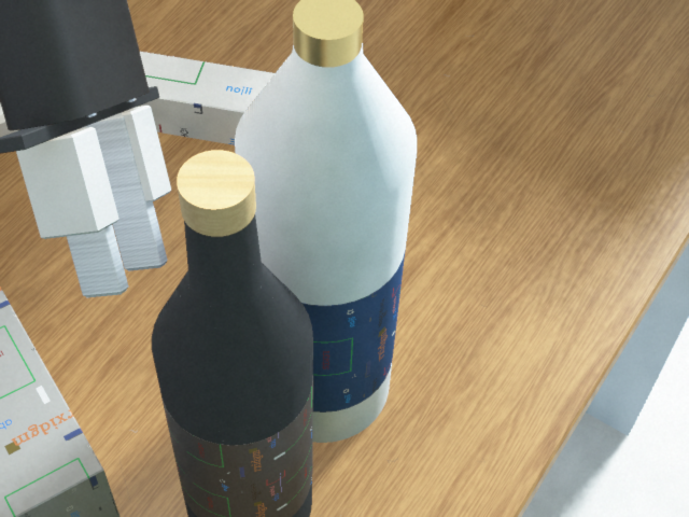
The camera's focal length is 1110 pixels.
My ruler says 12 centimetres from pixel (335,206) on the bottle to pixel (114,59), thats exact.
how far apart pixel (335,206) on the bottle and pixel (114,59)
12 centimetres

